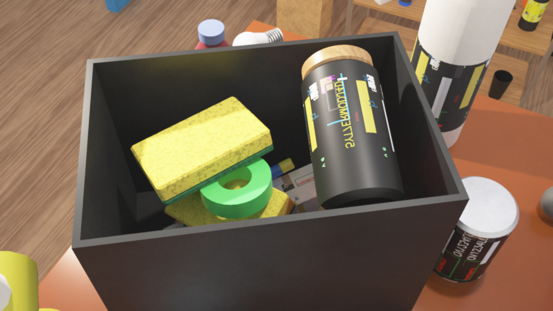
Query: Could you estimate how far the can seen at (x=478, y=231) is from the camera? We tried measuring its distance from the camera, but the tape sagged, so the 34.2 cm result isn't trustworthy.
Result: 53.9 cm
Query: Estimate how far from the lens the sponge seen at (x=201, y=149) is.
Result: 50.1 cm
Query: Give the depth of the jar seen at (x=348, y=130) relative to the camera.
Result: 45.6 cm
